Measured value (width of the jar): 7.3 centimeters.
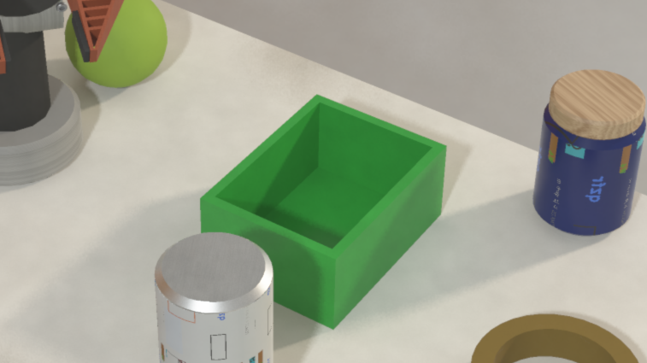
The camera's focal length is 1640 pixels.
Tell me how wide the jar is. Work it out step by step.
Physical size ≈ 7.3 cm (given)
There's nothing to calculate: the width is 7.3 cm.
